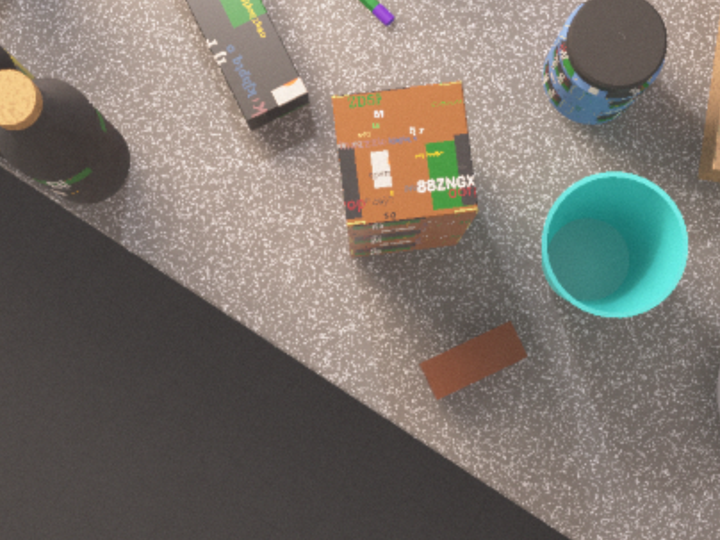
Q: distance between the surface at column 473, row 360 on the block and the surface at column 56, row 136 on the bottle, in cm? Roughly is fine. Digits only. 31
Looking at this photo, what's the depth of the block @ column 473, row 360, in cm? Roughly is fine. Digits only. 100
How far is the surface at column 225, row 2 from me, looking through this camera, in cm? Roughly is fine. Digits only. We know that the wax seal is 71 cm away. 100
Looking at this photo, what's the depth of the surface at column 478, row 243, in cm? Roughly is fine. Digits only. 103
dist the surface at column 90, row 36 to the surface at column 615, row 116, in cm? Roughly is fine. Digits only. 37
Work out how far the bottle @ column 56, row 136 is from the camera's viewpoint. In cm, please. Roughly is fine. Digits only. 86
